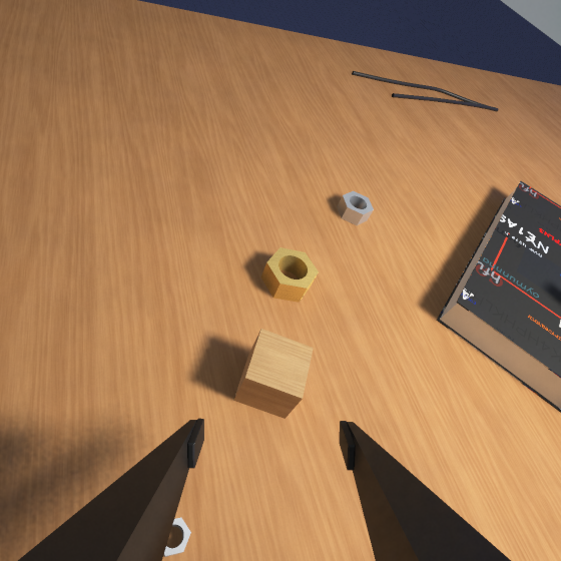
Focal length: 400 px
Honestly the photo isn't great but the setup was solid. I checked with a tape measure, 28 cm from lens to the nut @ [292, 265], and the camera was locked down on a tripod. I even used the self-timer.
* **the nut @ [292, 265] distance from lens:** 28 cm
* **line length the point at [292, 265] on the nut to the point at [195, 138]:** 16 cm
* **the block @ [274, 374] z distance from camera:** 20 cm
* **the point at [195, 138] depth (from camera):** 35 cm
